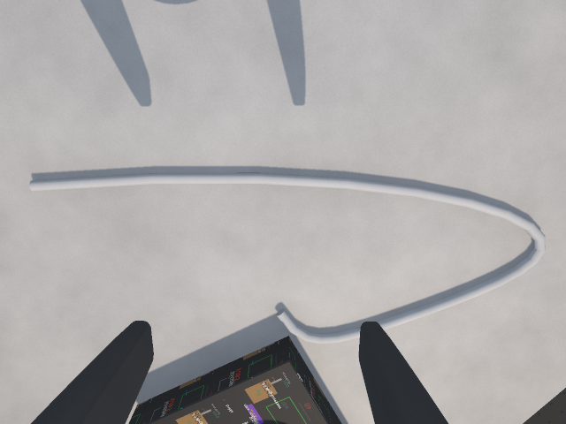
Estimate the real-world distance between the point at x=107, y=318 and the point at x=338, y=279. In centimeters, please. 15.5
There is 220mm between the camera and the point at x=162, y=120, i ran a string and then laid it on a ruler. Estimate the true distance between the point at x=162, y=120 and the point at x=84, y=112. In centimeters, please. 4.3
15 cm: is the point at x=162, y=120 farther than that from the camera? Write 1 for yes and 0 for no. 1
